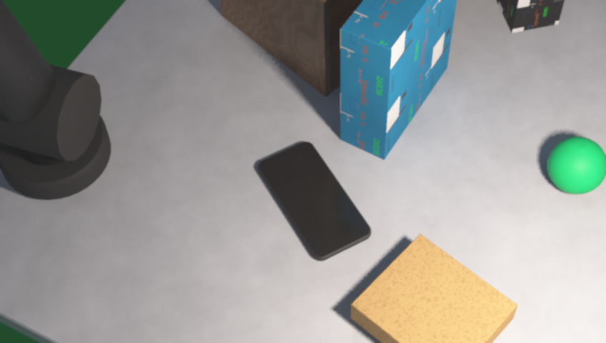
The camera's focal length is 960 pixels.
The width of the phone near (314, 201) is 7cm.
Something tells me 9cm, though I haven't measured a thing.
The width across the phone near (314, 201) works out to 7cm.
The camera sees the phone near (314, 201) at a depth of 112cm.
